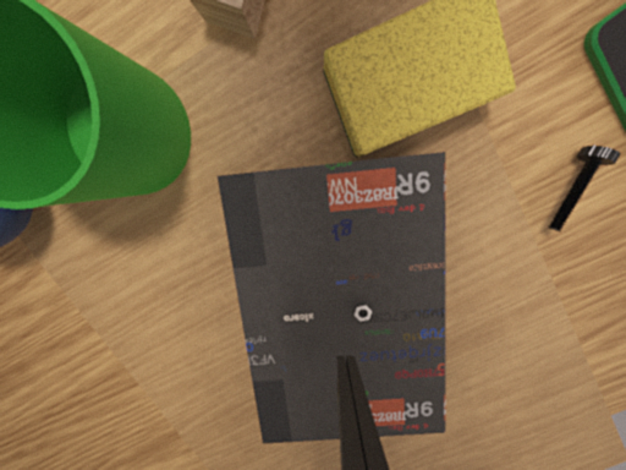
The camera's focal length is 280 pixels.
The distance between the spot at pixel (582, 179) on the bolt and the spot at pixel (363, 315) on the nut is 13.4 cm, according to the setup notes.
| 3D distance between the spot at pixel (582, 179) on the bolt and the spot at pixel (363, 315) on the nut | 13.4 cm. |
